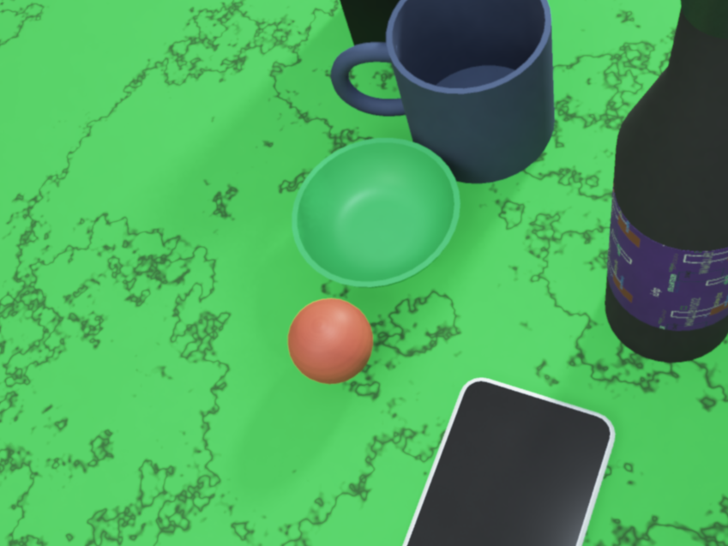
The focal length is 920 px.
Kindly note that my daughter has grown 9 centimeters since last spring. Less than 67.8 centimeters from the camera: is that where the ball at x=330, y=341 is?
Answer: yes
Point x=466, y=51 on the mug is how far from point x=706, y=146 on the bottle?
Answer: approx 24.5 centimeters
